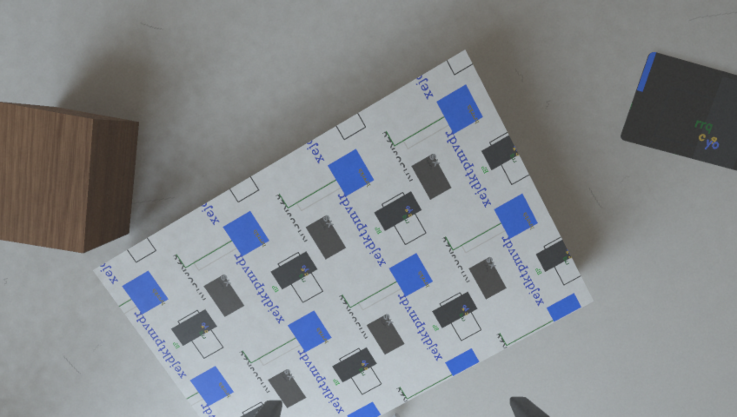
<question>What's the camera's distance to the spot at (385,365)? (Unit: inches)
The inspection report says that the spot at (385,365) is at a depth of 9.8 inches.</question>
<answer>9.8 inches</answer>
